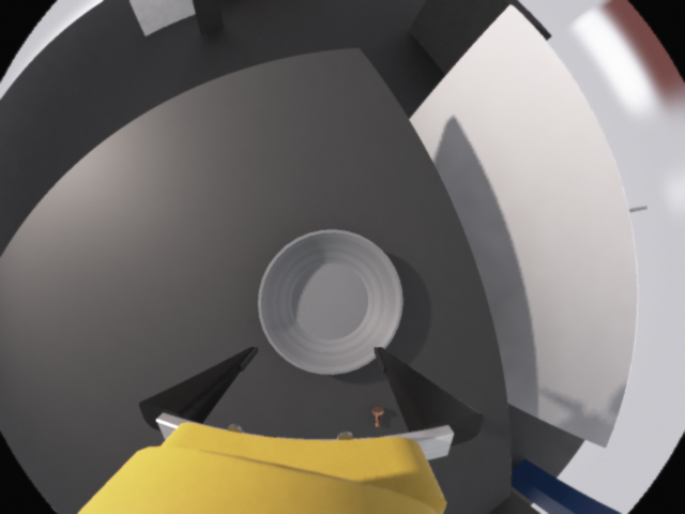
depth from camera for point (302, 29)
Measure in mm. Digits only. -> 966
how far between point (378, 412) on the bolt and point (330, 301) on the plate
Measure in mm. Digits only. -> 152
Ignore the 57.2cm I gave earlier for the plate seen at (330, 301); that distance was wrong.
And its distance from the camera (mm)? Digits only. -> 251
